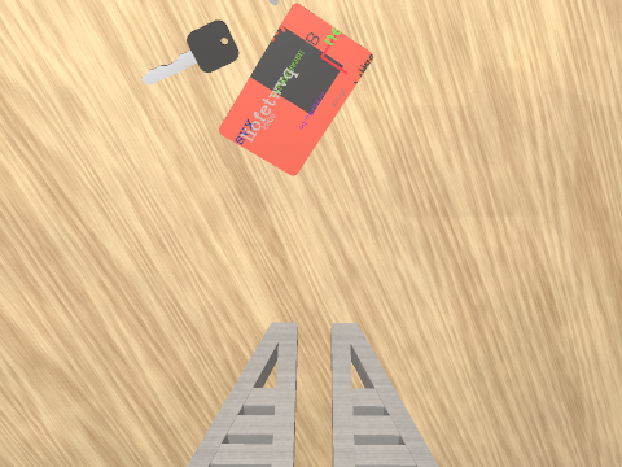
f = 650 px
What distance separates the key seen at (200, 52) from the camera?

Maybe 358 millimeters.

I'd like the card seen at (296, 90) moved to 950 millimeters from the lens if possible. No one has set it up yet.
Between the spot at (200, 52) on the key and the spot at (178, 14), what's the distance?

Just about 23 millimeters.

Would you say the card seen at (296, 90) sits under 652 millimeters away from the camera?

Yes.

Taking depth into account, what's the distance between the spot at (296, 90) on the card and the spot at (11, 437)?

My estimate is 317 millimeters.

